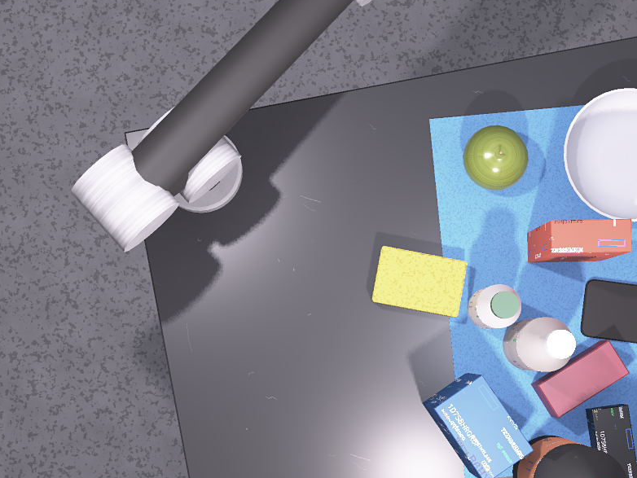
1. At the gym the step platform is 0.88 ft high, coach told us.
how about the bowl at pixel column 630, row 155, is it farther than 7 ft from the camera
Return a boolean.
false
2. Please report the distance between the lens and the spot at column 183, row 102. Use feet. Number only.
5.1
